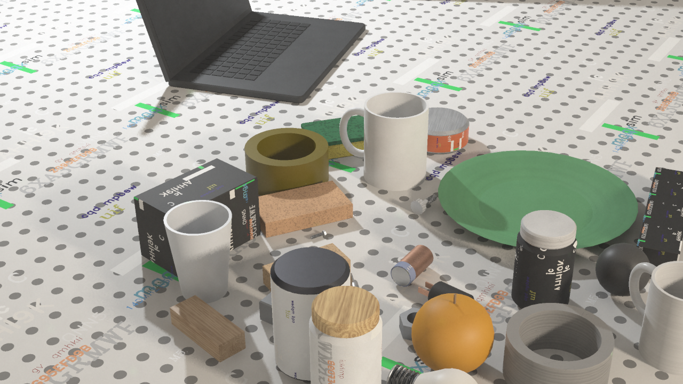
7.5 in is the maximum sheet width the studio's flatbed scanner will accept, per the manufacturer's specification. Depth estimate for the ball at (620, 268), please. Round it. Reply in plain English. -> Looks like 39 in.
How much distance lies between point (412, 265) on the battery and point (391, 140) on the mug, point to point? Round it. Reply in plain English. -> It comes to 8 in.
